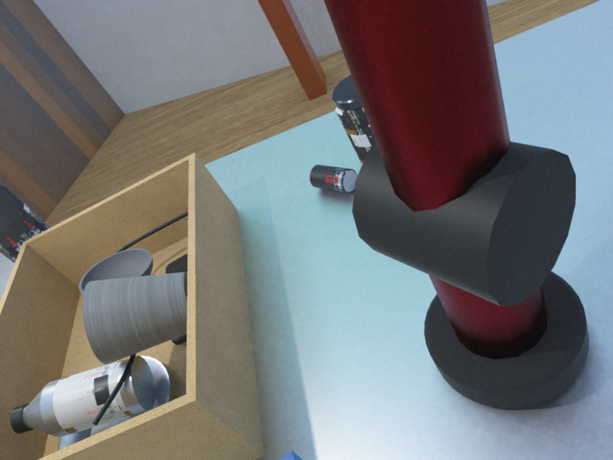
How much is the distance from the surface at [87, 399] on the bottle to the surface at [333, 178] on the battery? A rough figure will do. approximately 0.4 m
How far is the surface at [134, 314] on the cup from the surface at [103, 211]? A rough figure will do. approximately 0.29 m
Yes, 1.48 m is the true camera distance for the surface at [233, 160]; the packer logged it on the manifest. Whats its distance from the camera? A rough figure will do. 1.48 m
